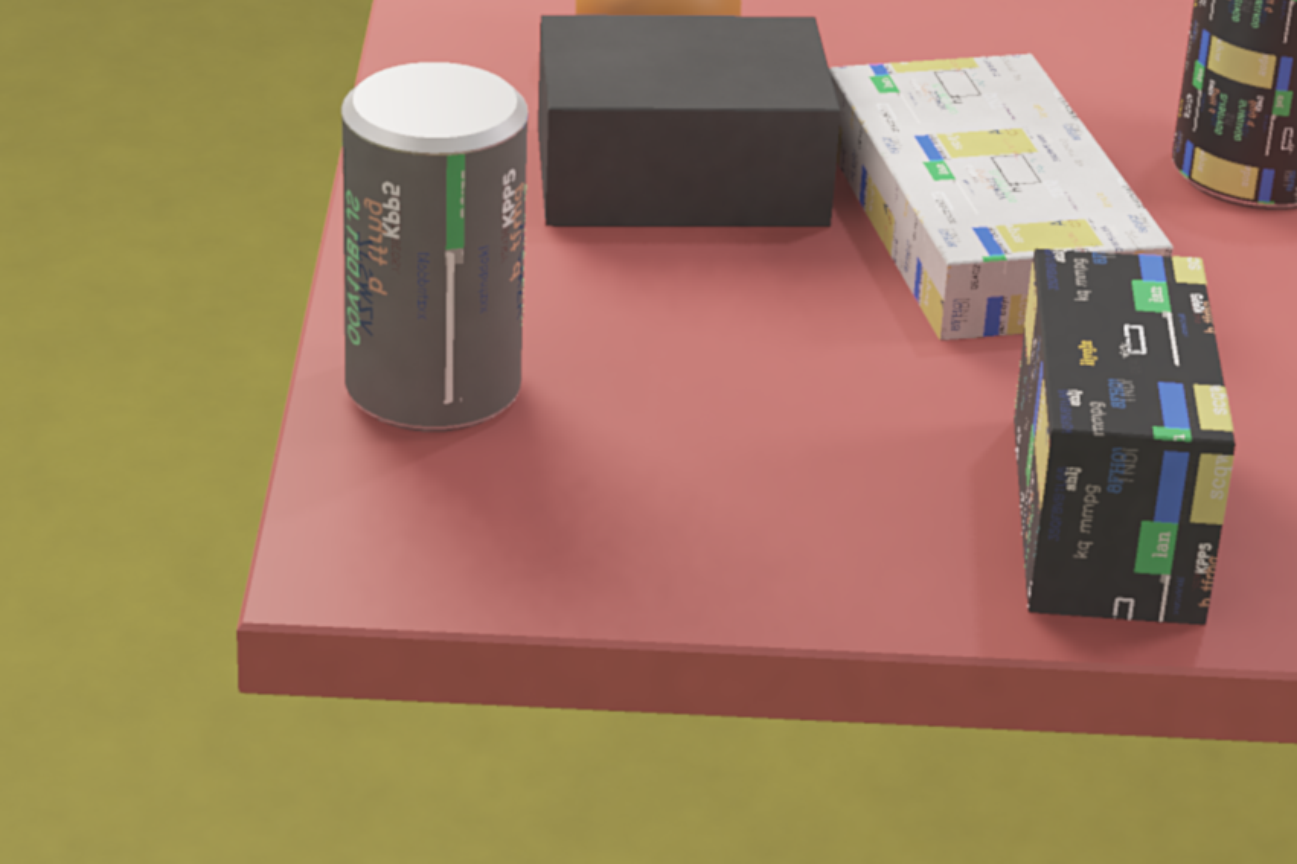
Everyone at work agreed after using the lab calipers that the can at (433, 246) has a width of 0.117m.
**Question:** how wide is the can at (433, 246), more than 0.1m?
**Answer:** Yes.

